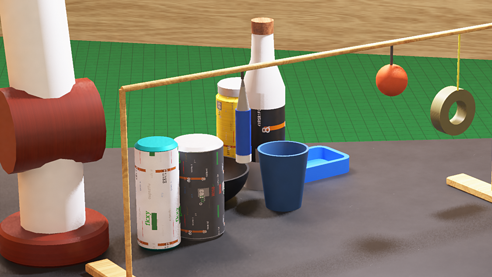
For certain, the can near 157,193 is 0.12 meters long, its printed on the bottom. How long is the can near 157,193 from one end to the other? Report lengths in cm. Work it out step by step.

Real span = 12.0 cm (given)
So the length is 12.0 cm.
